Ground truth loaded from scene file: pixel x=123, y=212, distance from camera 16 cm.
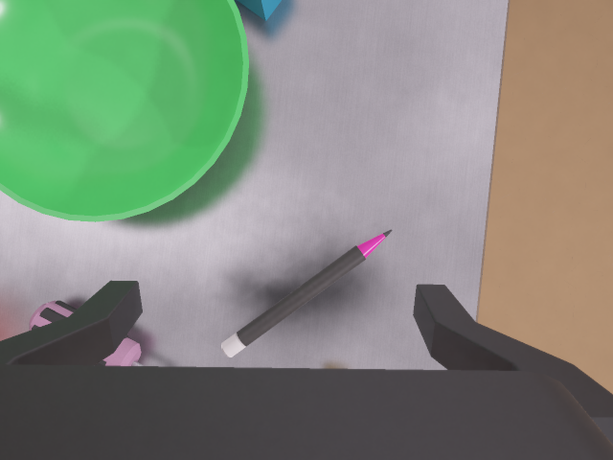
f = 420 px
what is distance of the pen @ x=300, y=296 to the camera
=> 17.7 cm from the camera.
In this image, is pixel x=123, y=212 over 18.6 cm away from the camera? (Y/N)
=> N.
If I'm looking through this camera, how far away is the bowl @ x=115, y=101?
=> That's 18.6 cm.
